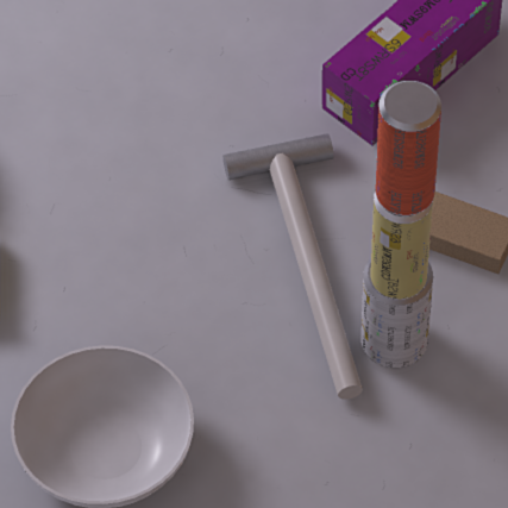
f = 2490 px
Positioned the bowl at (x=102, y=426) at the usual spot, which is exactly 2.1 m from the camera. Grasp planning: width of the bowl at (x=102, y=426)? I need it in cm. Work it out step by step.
Depth: about 210.0 cm, as given
Opposite edges: (11, 426), (193, 426)
Apparent span = 193 - 11 = 182 px
True span = depth * apparent span / focal length = 210.0 * 182 / 2490 = 15.3 cm
